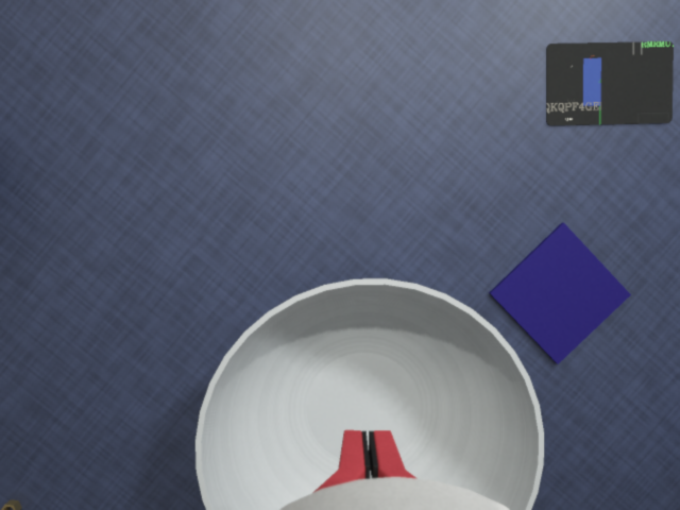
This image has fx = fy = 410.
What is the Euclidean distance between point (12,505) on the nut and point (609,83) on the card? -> 49.4 cm
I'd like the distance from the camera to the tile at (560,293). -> 27.7 cm
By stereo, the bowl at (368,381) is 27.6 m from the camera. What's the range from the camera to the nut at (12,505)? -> 27.4 cm
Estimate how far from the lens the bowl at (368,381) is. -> Roughly 27.6 cm. The 27.6 m figure must have the wrong number or unit.
